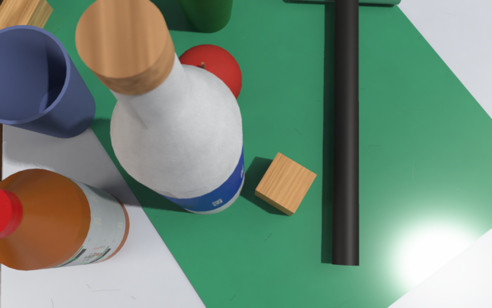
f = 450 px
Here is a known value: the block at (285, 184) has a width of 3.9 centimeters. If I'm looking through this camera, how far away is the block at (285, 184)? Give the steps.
Real size ~ 3.9 cm (as stated)
Opposite edges: (265, 172), (304, 195)
Apparent size = sqrt((304 - 265)**2 + (195 - 172)**2) = 45 px
Distance from the camera = focal length * real size / apparent size = 450 * 3.9 / 45 = 39.0 cm
